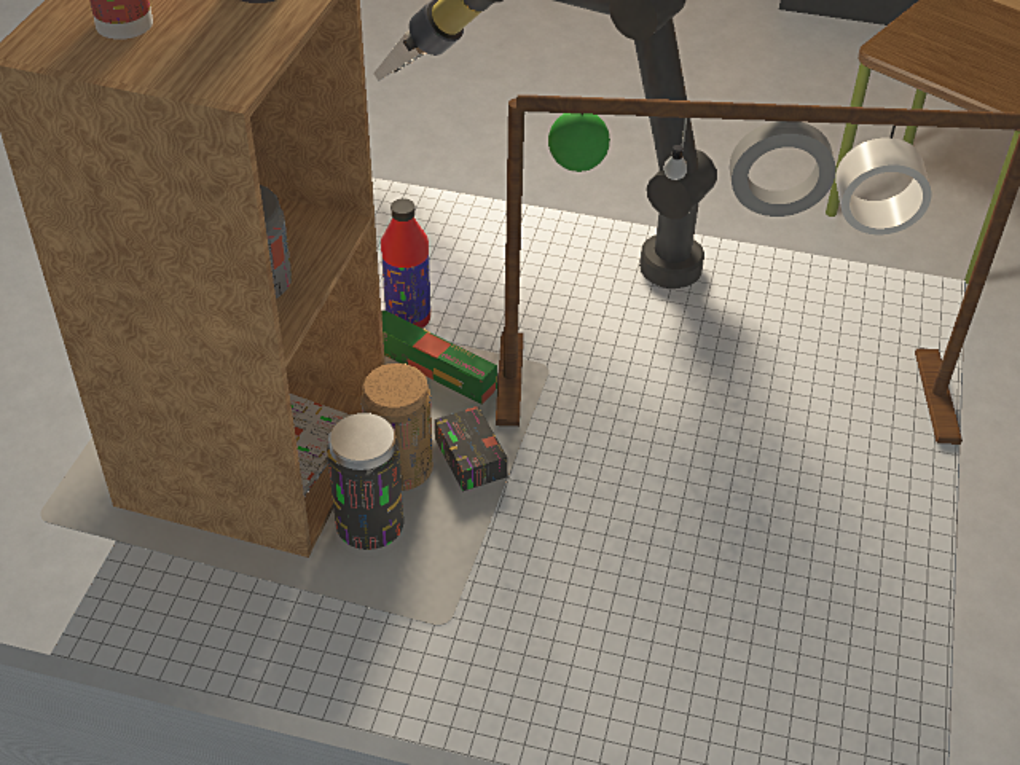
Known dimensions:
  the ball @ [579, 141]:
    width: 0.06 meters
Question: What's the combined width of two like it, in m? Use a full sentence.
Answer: It works out to 0.12 meters.

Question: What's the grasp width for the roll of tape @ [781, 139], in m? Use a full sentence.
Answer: The true width of the roll of tape @ [781, 139] is 0.1 meters.

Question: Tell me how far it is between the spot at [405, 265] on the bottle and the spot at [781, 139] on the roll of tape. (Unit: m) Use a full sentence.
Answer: A string stretched from the spot at [405, 265] on the bottle to the spot at [781, 139] on the roll of tape would measure 0.48 meters.

